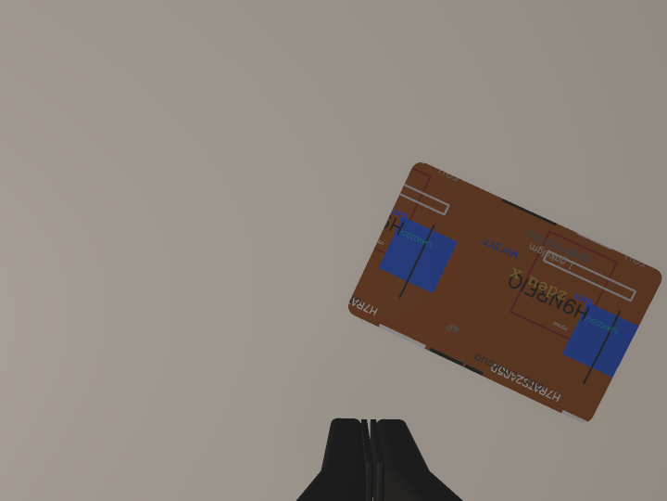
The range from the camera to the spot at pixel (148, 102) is 0.184m.
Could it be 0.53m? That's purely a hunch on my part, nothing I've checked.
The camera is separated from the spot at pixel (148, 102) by 0.184m.
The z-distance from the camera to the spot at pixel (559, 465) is 0.181m.
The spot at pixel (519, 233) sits 0.178m from the camera.
